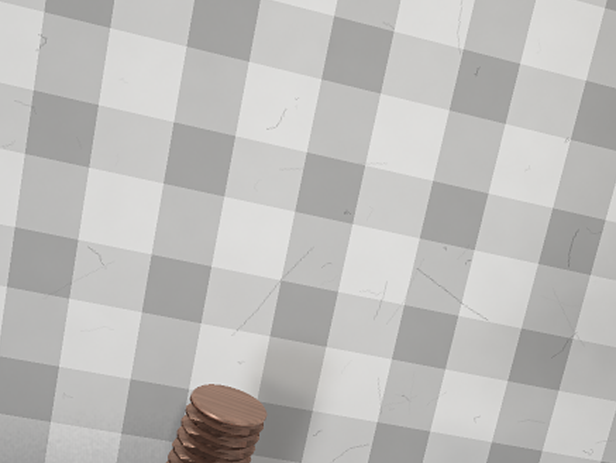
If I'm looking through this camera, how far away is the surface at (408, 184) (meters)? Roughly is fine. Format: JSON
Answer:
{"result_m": 0.15}
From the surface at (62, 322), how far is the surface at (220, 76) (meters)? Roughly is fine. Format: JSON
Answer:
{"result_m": 0.08}
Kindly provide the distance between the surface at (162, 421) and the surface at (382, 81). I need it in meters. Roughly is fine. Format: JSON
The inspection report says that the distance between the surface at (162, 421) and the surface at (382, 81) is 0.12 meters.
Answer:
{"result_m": 0.12}
